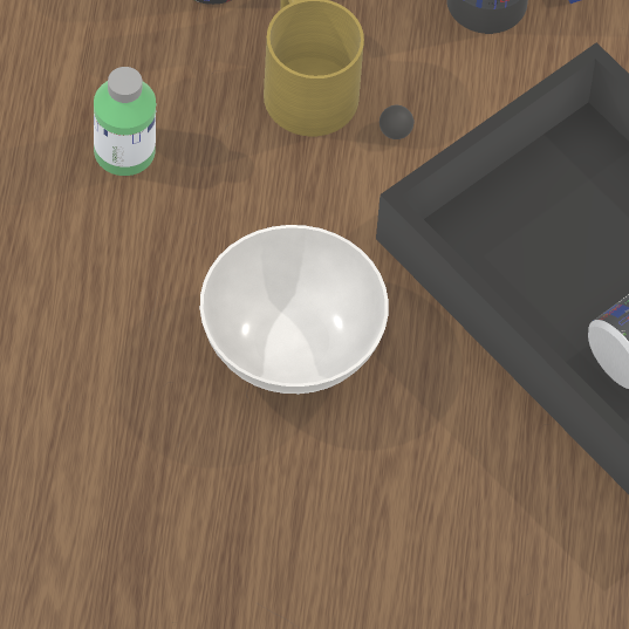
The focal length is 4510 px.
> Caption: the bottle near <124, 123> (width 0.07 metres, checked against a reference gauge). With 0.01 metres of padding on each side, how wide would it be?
0.09 metres
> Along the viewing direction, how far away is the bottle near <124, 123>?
roughly 5.21 metres
